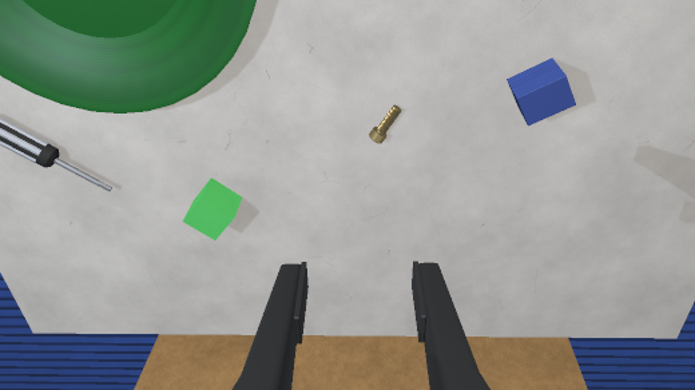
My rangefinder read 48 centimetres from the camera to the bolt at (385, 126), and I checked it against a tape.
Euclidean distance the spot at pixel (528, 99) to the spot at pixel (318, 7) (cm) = 18.6
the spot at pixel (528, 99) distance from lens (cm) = 42.6
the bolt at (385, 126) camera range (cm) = 48
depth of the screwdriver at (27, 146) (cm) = 50.1
